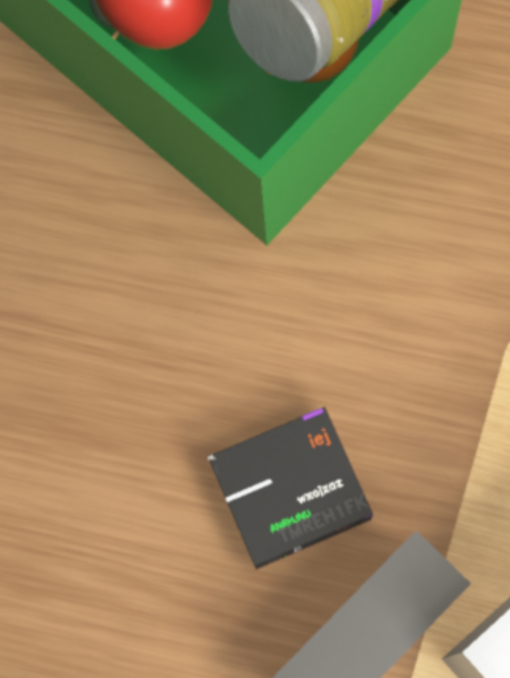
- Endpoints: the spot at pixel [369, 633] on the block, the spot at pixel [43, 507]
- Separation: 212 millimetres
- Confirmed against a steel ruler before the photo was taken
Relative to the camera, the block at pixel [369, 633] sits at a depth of 677 millimetres.
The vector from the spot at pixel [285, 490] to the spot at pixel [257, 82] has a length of 263 millimetres.
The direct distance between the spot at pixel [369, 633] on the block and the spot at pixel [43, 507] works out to 212 millimetres.
